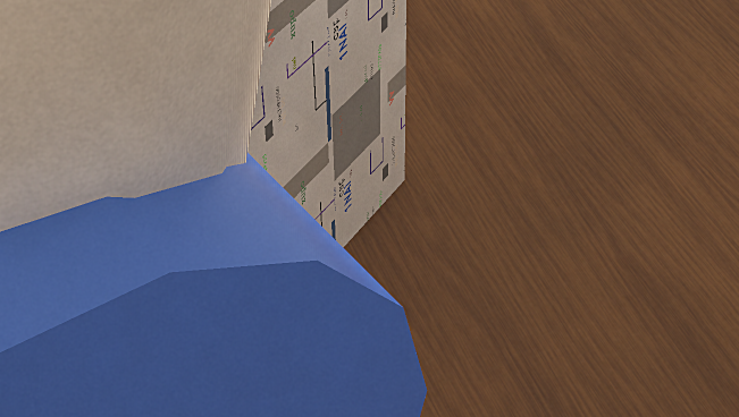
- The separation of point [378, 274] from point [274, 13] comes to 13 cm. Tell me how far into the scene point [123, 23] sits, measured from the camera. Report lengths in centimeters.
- Roughly 15.4 cm.
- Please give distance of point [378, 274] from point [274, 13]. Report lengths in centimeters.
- 13 cm.
